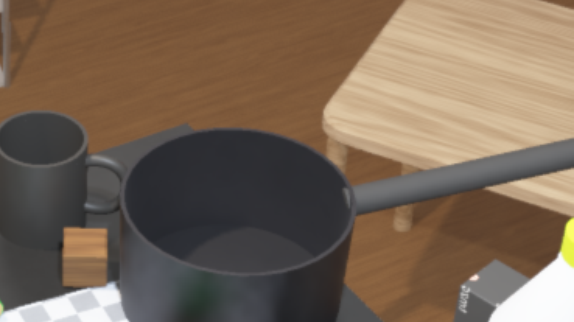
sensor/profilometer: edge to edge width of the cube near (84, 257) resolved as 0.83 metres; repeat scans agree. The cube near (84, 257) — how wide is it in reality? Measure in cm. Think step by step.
0.83 metres can't be right, so I'll go by the picture.
Distance ≈ 138.2 cm
Endpoints: (64, 258), (106, 258)
Span in pixels = 106 - 64 = 42 px
Focal length ≈ 1850 px
Real span = distance × span in pixels / focal length = 138.2 × 42 / 1850 = 3.1 cm
